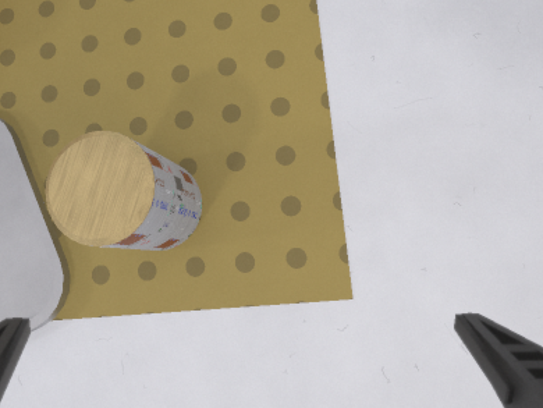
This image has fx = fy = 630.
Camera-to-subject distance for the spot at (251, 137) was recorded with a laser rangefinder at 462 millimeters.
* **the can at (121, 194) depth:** 343 millimeters
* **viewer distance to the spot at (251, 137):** 462 millimeters
